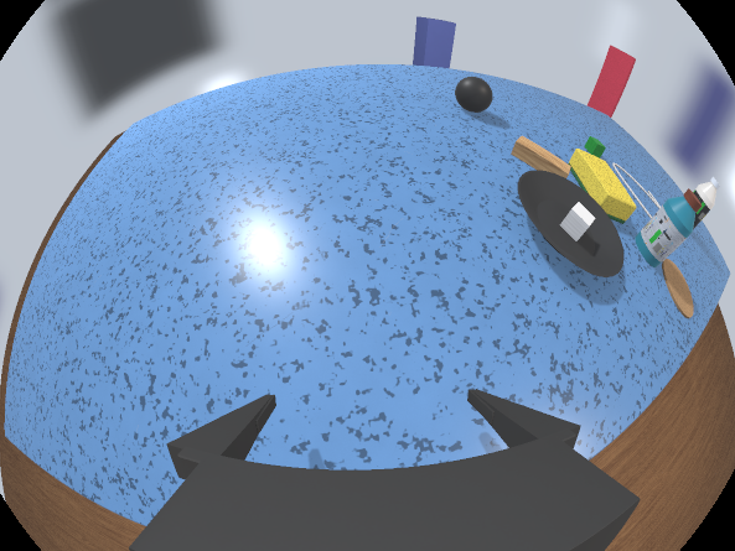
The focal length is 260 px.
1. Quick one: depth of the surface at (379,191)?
About 9.6 in.
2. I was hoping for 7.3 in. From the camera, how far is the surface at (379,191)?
9.6 in from the camera.
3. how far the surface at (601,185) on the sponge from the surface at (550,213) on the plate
roughly 4.6 in
